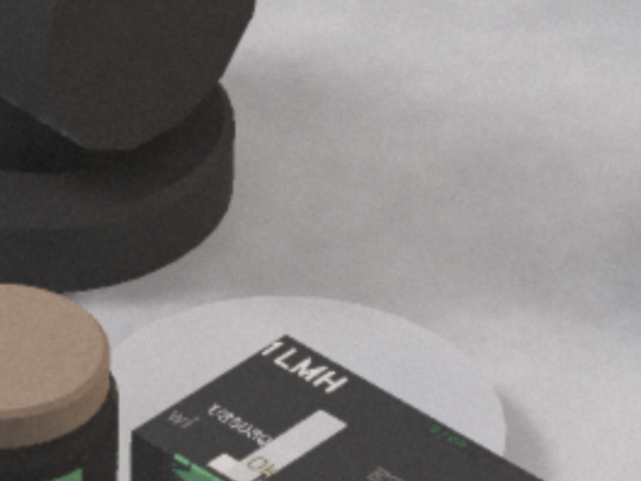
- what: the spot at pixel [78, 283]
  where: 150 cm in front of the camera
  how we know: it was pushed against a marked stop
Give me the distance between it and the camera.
It's 150 cm.

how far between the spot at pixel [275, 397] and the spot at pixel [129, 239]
39 cm

